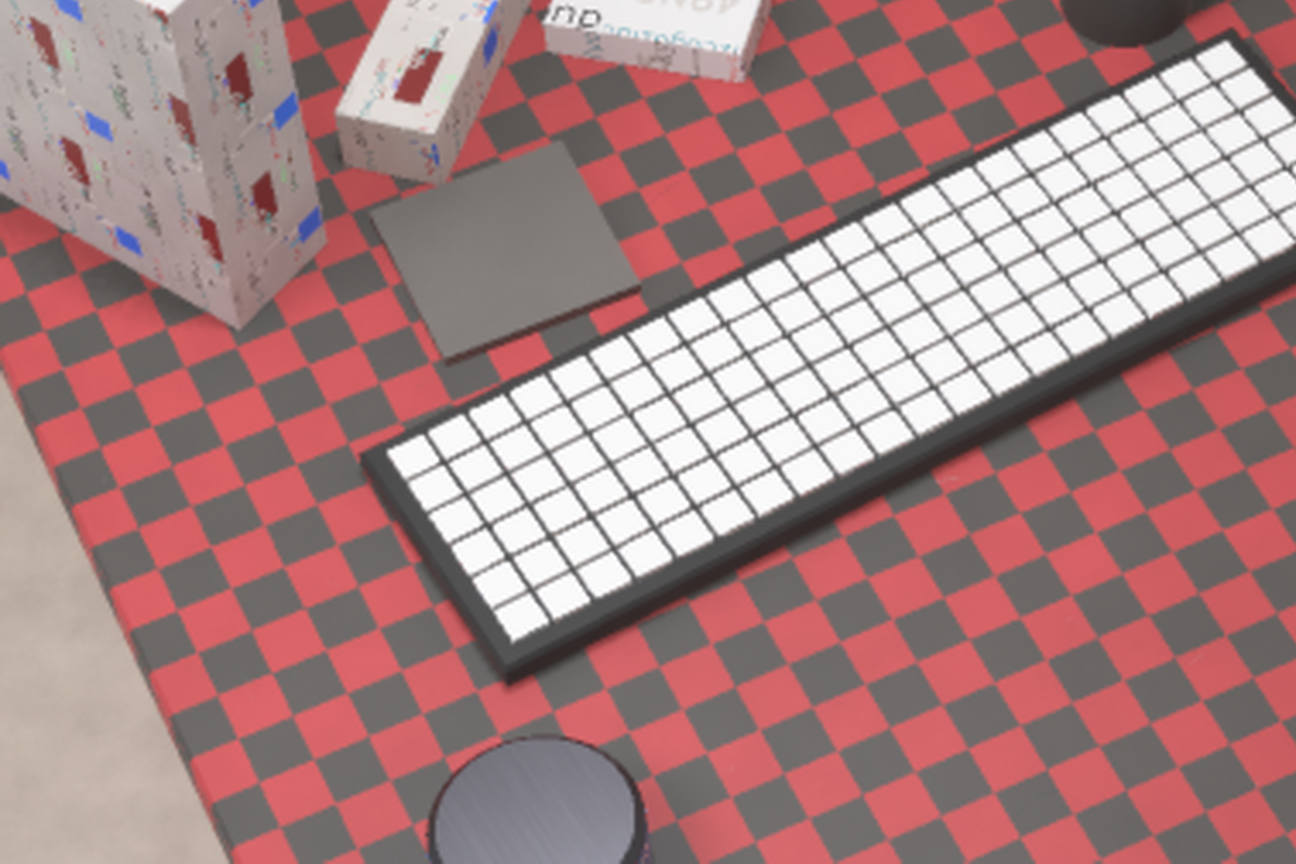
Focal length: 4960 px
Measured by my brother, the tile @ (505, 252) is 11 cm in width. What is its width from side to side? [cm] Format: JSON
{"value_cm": 11}

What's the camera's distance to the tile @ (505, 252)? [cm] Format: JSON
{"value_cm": 261}

